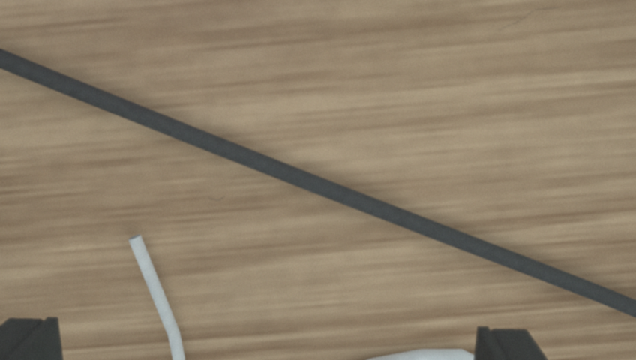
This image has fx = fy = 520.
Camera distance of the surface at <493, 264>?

Roughly 16.2 centimeters.

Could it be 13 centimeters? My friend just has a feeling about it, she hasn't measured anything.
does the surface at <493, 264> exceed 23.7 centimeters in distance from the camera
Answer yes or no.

No.

